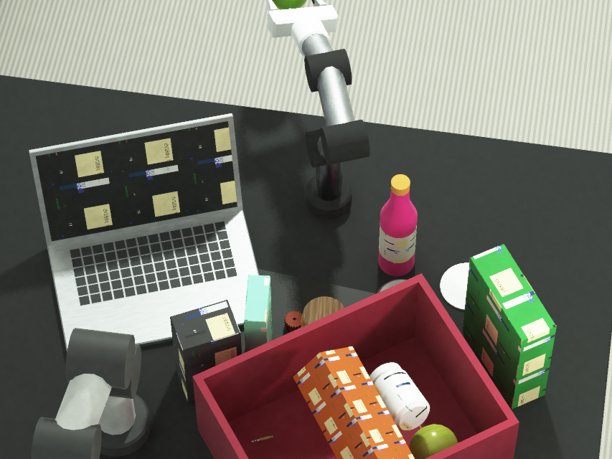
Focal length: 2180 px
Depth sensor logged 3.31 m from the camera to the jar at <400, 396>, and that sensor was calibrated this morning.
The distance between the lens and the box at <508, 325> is 3.33 m.
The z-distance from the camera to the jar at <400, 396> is 3.31 m.
